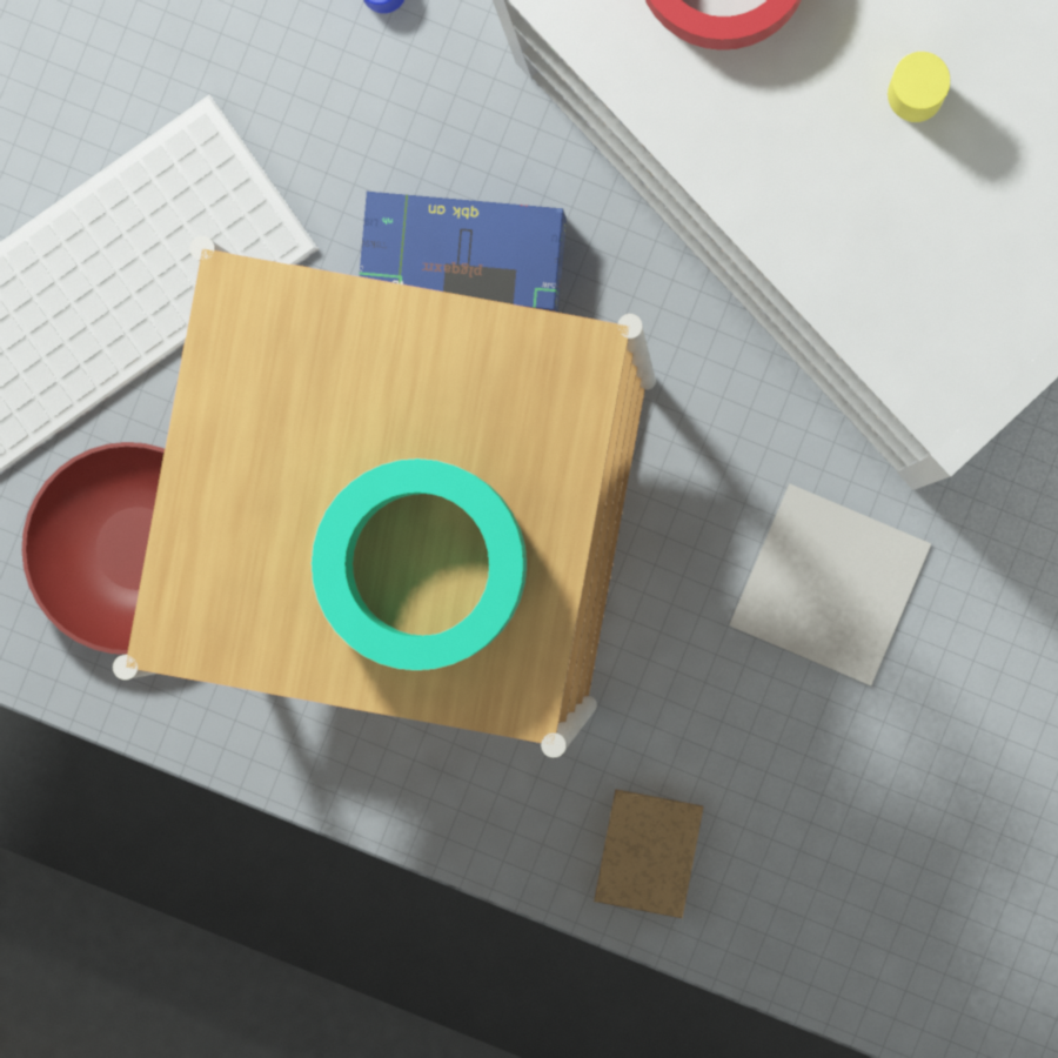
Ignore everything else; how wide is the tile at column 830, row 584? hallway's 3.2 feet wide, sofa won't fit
I'd say 0.3 feet.
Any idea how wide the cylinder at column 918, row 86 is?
It measures about 0.1 feet.
